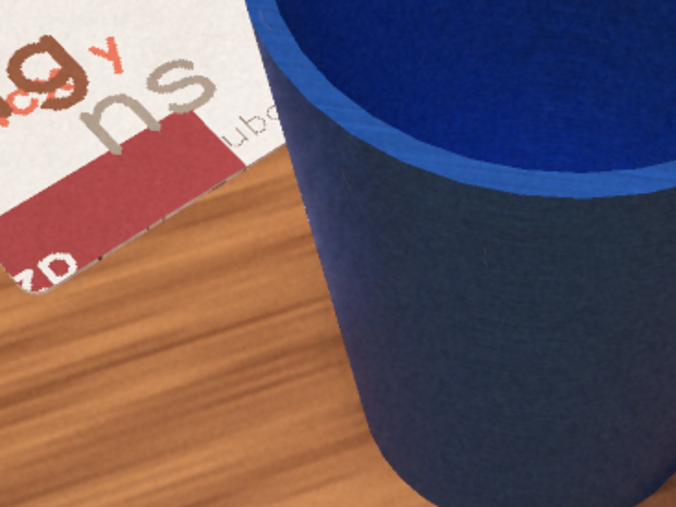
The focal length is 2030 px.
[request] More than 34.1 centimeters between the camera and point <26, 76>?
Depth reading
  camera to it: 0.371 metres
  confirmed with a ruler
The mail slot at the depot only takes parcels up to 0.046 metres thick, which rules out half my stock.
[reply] Yes.
